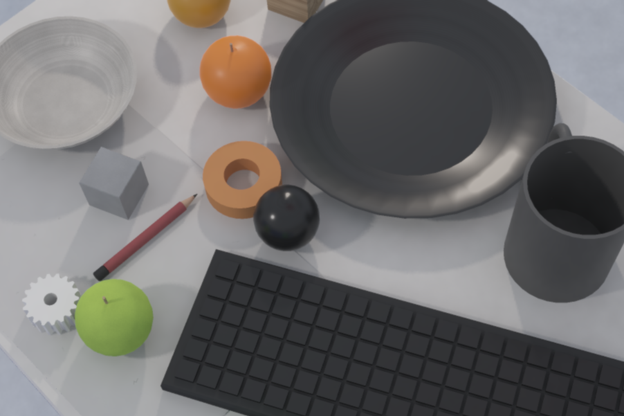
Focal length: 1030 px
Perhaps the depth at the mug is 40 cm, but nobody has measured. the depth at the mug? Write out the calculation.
True size ≈ 14.1 cm
Edge pixels: (530, 294), (606, 141)
Apparent size = √((606 - 530)² + (294 - 141)²) = 171 px
Depth = focal length × true size / apparent size = 1030 × 14.1 / 171 = 84.9 cm
